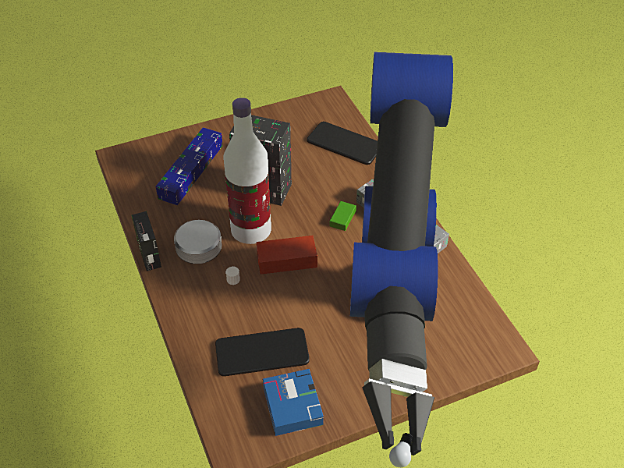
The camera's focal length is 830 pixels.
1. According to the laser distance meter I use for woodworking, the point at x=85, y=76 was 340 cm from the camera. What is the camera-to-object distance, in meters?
3.4 m
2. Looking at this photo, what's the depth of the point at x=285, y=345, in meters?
1.39 m
